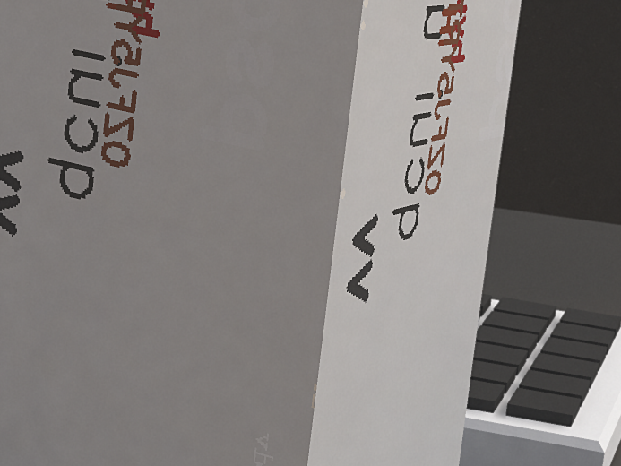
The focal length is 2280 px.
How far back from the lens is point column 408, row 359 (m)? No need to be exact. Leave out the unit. 0.39
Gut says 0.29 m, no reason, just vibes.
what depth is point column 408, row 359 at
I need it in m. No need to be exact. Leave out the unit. 0.39
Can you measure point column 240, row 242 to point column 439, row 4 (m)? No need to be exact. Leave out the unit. 0.05
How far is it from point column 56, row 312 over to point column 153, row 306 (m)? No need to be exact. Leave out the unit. 0.02
